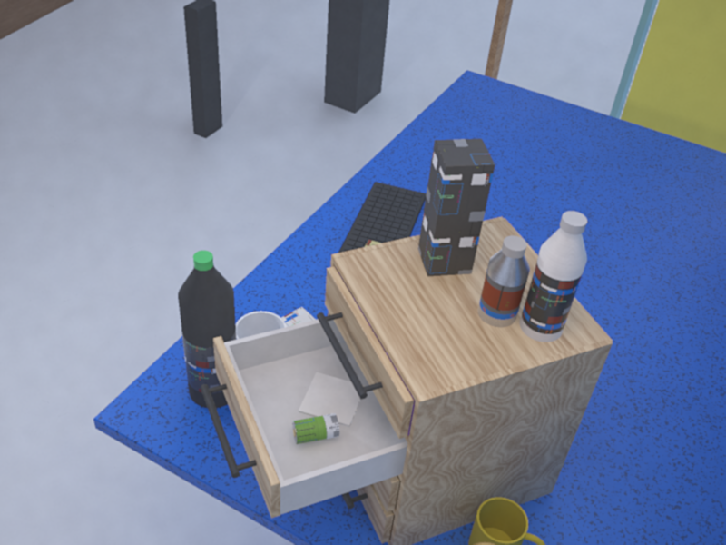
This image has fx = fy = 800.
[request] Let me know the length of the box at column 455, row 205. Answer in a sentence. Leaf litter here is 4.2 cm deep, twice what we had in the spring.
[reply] Along its longest axis, the box at column 455, row 205 measures 19.9 cm.
